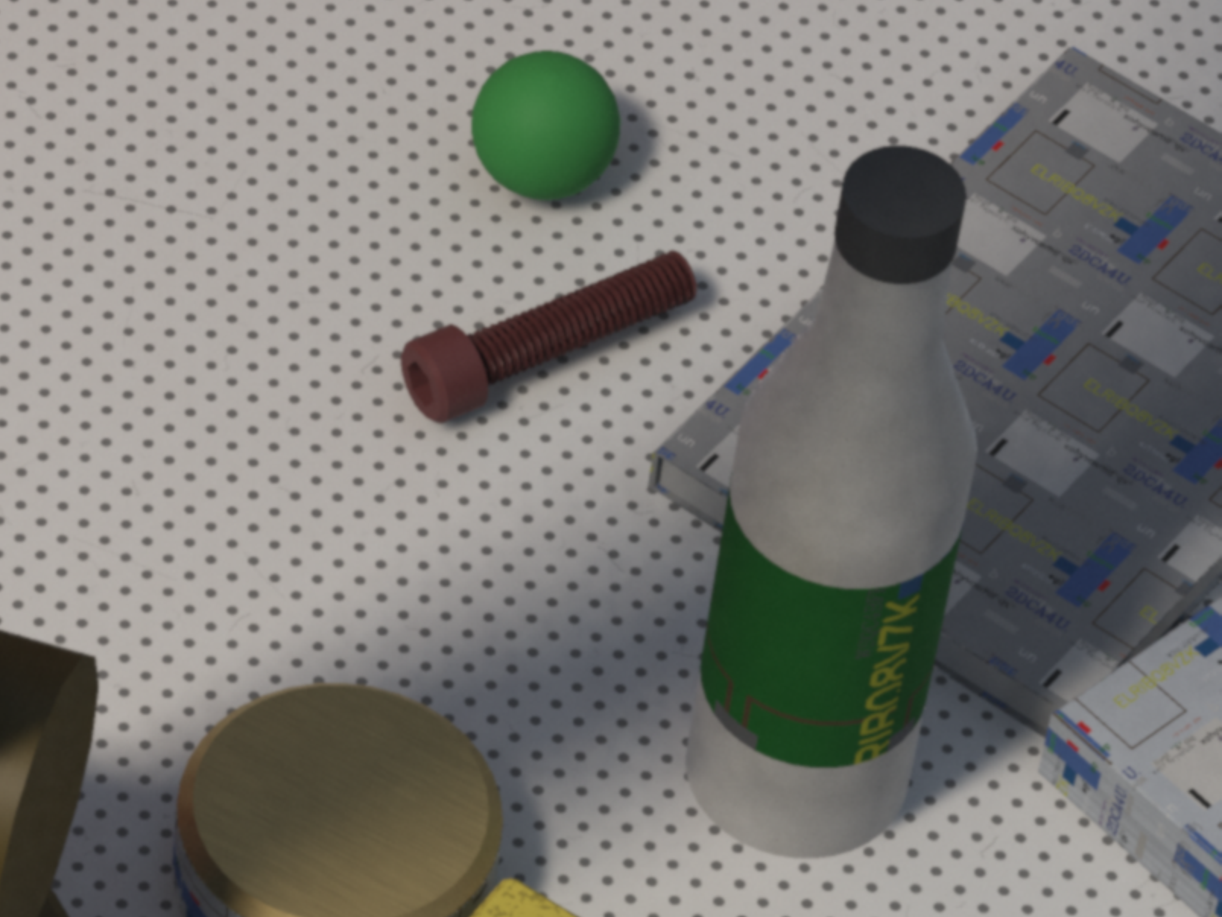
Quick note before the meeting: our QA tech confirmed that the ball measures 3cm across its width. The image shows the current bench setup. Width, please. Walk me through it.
True size ≈ 3.0 cm (given)
No estimate is needed, so the answer is 3.0 cm.
